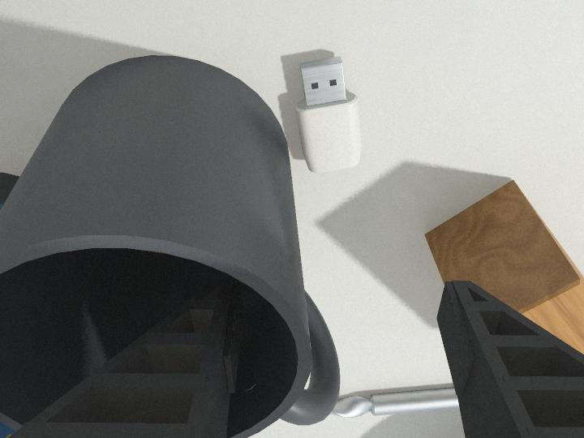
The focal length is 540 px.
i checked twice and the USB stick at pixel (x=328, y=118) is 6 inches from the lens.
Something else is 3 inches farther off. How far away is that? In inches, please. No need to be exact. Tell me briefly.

Going by the figure you gave, it's 9 inches.

